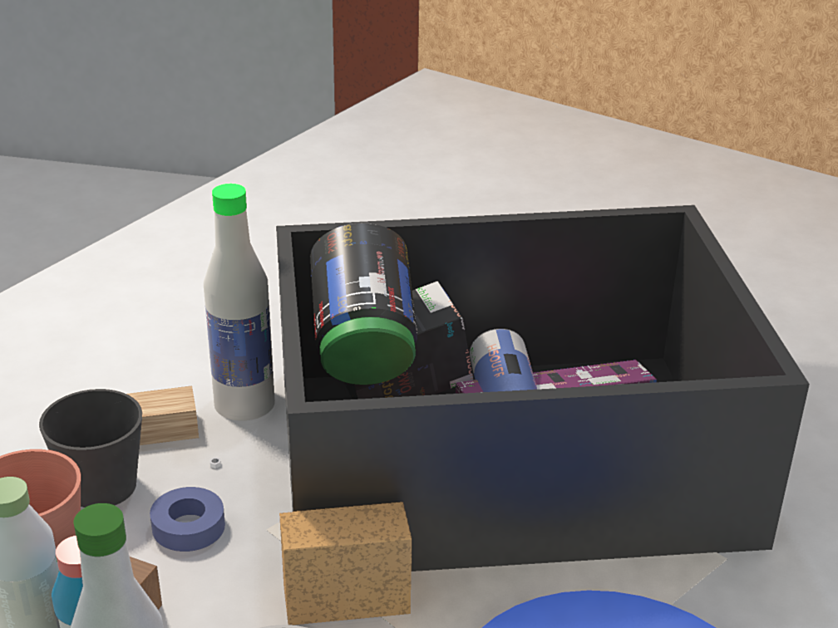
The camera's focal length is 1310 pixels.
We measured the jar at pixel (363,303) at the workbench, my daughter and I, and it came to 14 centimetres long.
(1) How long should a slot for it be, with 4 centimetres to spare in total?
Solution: 18 centimetres.
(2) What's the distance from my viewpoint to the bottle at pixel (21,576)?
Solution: 94.8 centimetres.
